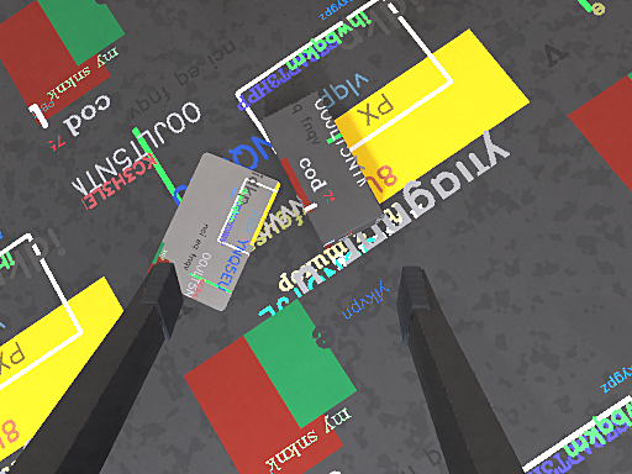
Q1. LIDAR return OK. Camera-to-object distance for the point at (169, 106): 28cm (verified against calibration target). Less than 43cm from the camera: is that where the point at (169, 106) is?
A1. yep

